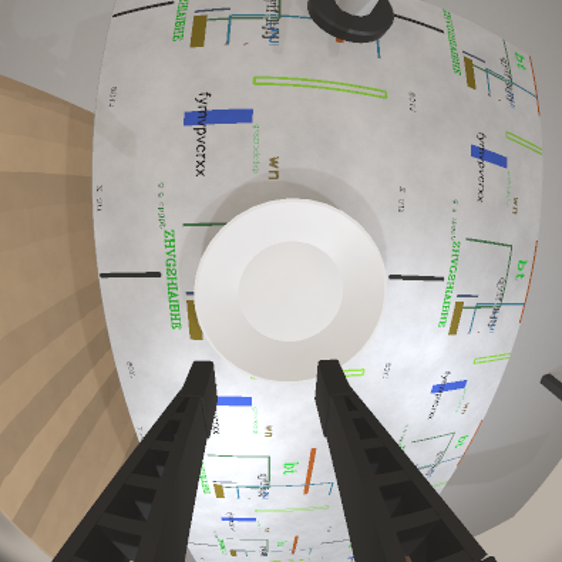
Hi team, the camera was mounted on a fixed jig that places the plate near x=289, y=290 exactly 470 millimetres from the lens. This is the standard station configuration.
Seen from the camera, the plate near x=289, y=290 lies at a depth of 470 millimetres.
